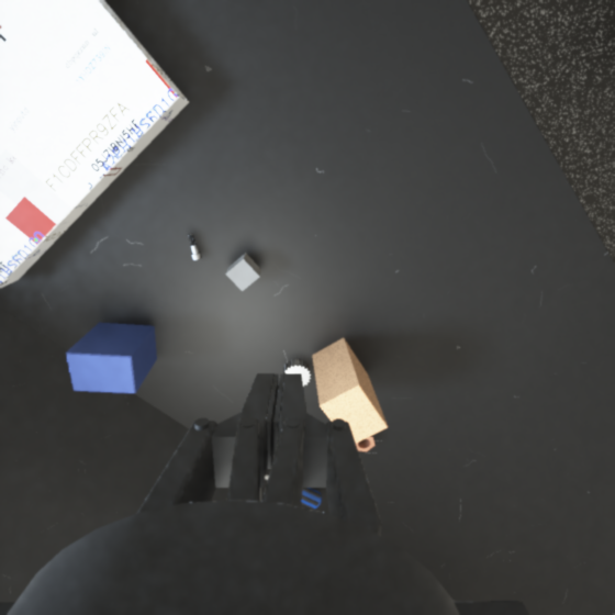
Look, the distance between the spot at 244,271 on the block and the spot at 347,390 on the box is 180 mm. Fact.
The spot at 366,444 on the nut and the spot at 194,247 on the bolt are 397 mm apart.
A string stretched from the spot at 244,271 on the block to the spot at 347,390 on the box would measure 180 mm.
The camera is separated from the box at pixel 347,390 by 377 mm.
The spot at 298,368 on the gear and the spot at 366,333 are 107 mm apart.
